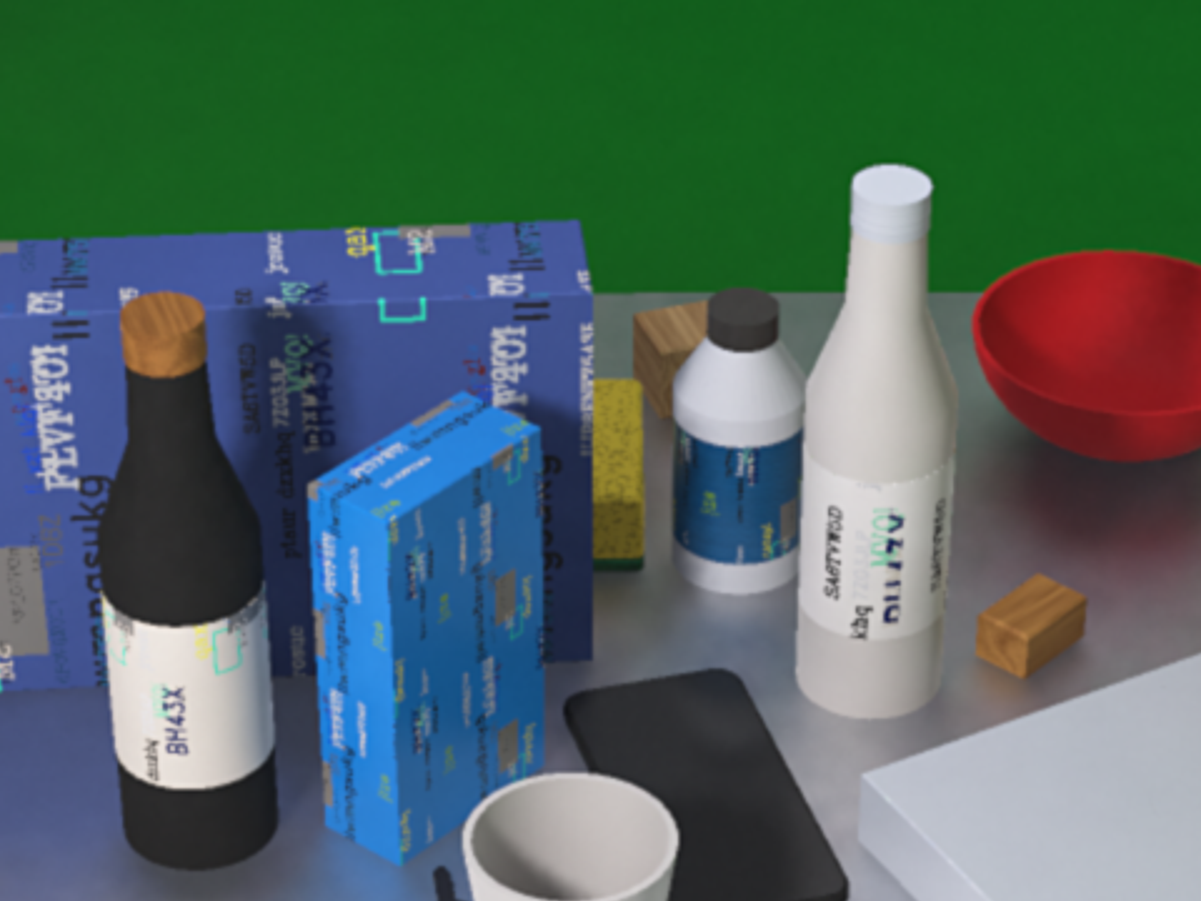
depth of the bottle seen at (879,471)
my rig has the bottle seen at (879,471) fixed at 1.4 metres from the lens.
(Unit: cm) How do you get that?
Depth = 140.0 cm (from the question)
No estimate is needed, so the answer is 140.0 cm.
